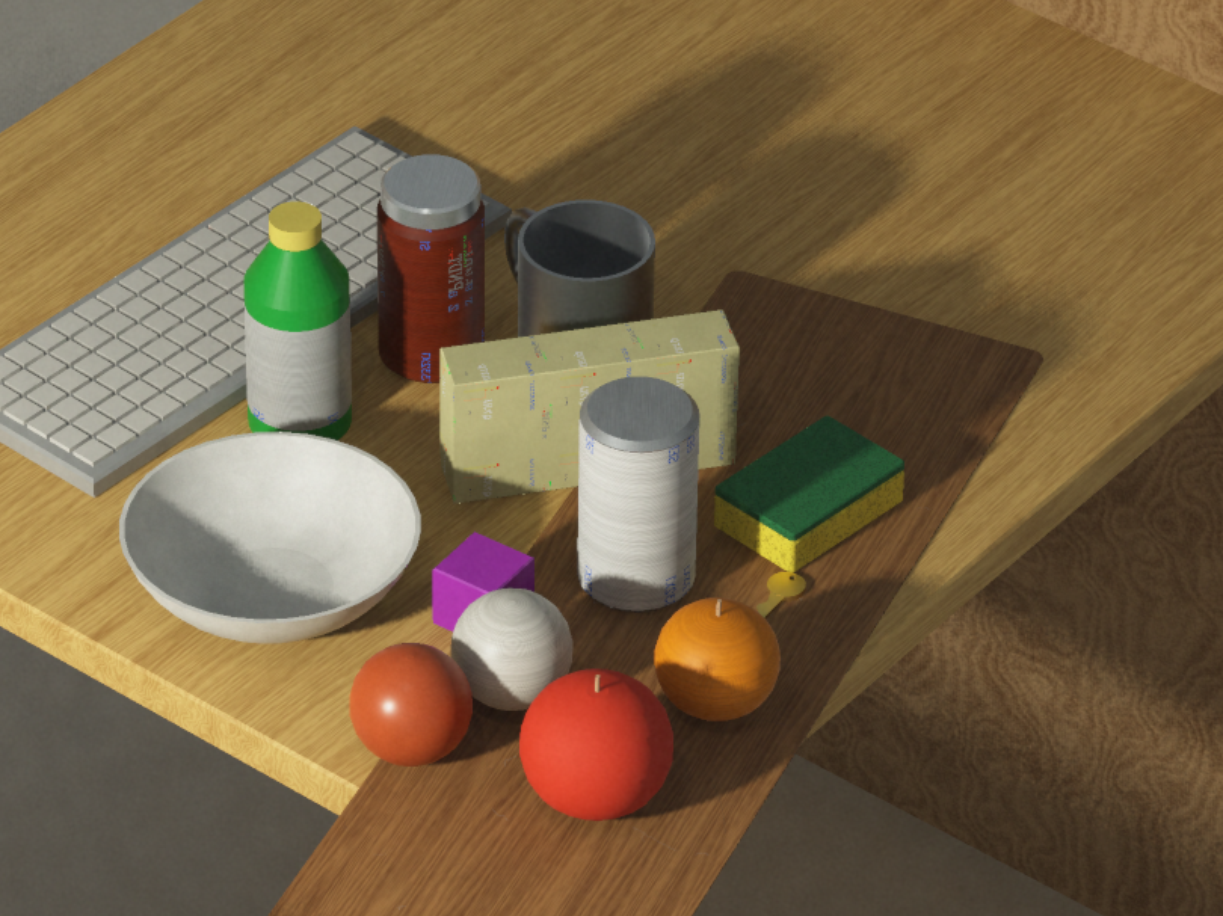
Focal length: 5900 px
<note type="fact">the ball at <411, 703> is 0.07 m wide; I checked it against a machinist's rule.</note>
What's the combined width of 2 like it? 0.14 m
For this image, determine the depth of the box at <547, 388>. around 3.56 m
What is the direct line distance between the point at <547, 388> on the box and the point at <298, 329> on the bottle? around 0.16 m
